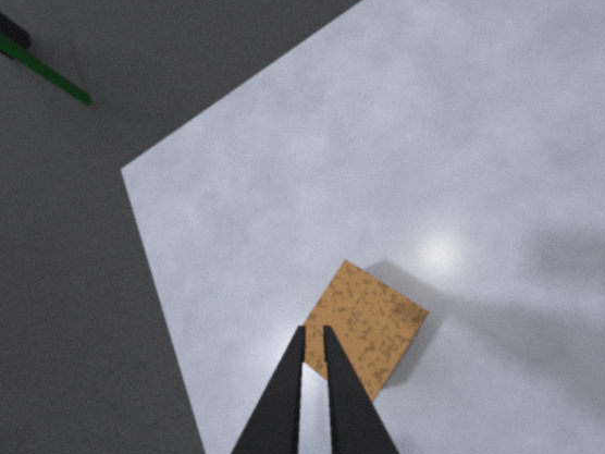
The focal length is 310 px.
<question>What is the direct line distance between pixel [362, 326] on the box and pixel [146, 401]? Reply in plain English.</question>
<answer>From pixel [362, 326] on the box to pixel [146, 401] it is 1.328 meters.</answer>
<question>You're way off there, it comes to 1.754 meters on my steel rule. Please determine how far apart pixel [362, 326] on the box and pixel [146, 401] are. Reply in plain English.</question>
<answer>The direct distance between pixel [362, 326] on the box and pixel [146, 401] works out to 1.754 meters.</answer>
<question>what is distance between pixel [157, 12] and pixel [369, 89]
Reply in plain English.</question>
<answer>Straight-line distance, pixel [157, 12] to pixel [369, 89]: 2.683 meters.</answer>
